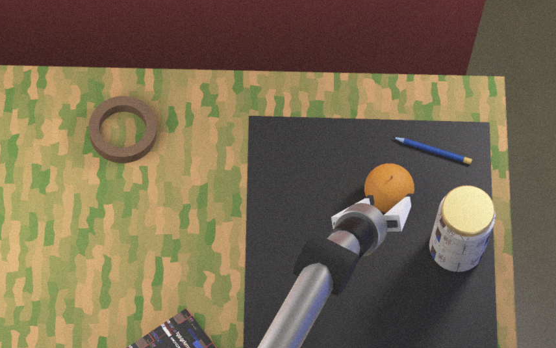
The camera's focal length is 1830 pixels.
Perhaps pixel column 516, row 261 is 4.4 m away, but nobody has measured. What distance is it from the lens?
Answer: 3.73 m
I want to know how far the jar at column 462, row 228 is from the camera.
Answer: 2.73 m
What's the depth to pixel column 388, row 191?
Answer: 2.85 m
